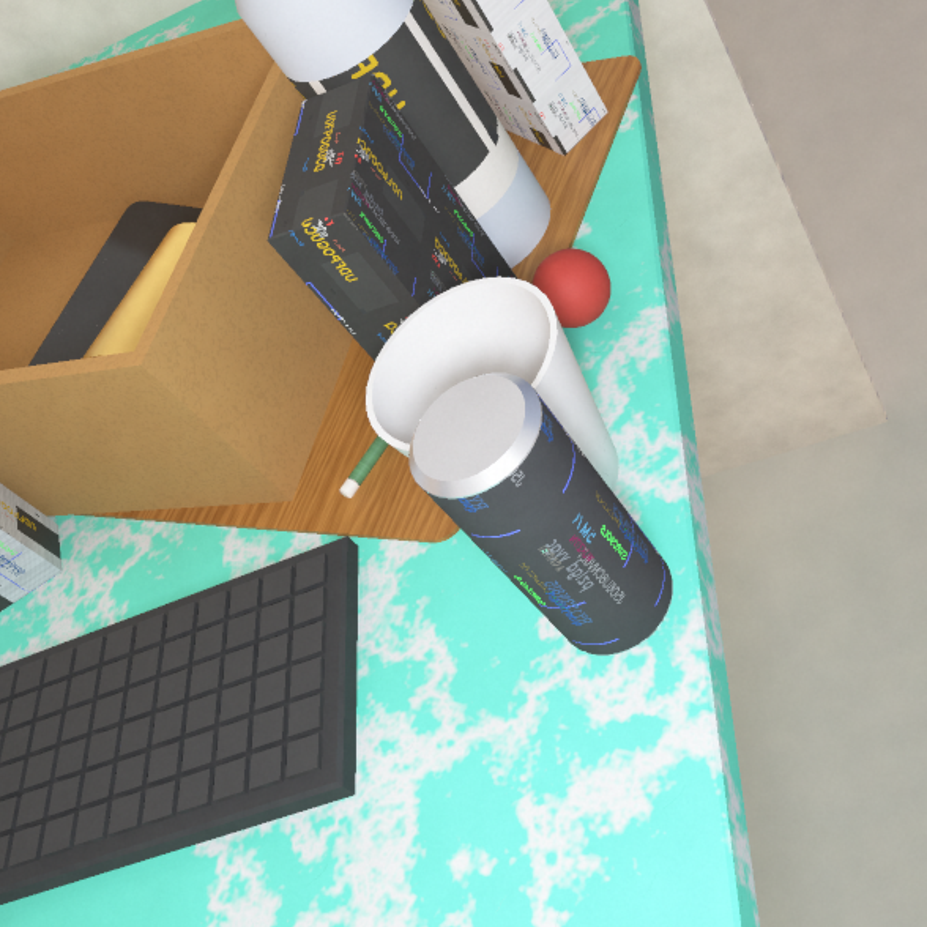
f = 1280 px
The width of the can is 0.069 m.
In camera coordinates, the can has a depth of 0.609 m.
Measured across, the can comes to 0.069 m.
